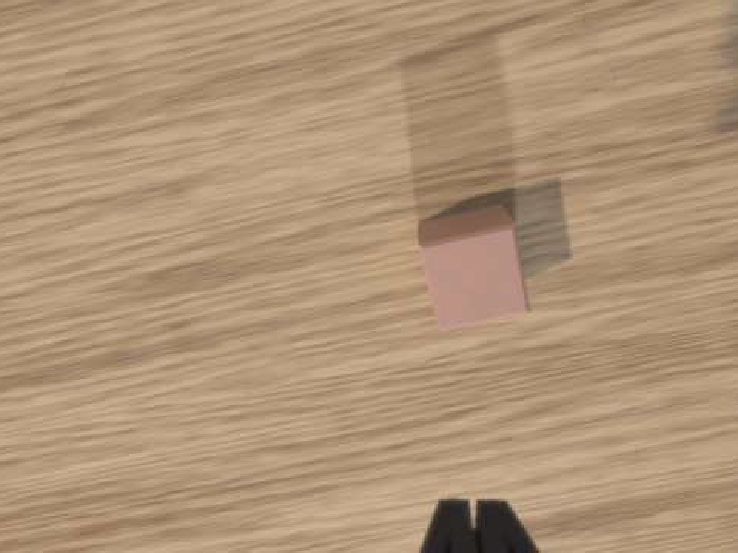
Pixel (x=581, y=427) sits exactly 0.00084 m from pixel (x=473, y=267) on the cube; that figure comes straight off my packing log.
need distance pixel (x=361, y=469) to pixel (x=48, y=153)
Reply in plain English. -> 0.163 m
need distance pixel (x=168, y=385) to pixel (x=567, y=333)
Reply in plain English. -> I get 0.154 m.
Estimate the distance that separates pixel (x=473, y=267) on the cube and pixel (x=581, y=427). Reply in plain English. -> I think there's been a mix-up: it looks like 0.095 m, not 0.00084 m.
